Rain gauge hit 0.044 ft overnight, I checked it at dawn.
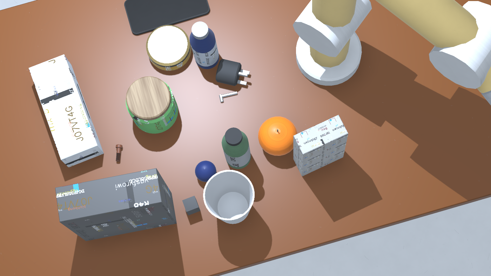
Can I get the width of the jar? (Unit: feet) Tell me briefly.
roughly 0.3 ft

